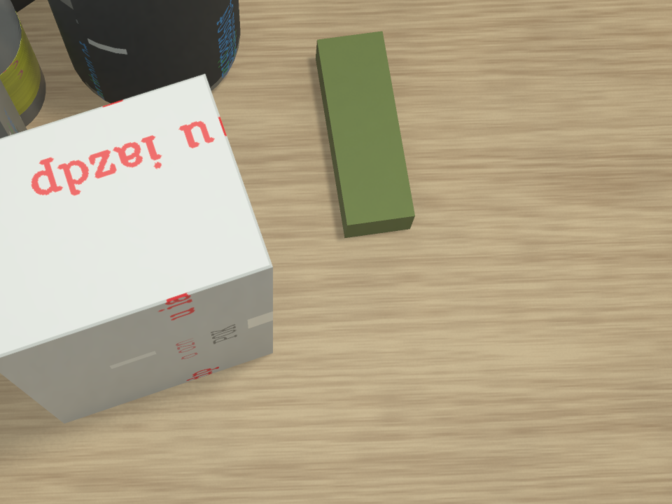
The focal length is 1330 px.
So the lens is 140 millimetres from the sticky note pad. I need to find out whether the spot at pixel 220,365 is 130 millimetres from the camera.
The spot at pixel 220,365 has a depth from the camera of 553 millimetres.
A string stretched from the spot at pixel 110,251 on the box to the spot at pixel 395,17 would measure 244 millimetres.
